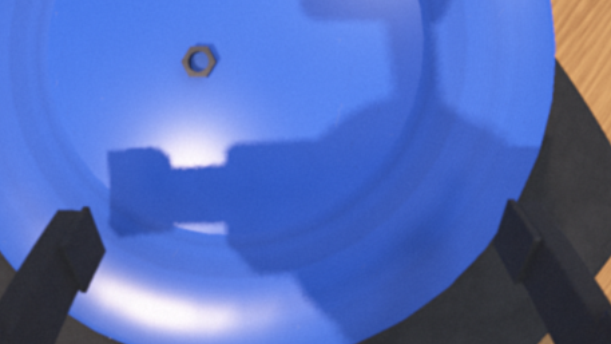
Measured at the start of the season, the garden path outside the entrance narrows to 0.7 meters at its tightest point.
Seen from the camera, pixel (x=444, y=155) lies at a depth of 0.13 meters.
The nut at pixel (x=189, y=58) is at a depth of 0.12 meters.
